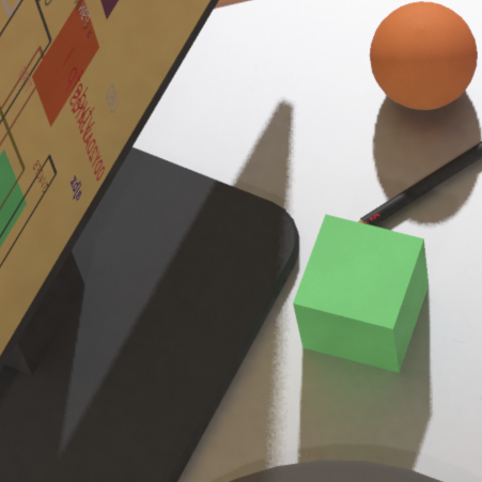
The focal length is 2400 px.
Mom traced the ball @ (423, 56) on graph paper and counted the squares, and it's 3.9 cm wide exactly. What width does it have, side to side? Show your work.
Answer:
Real size ≈ 3.9 cm (your figure)
Answer: 3.9 cm
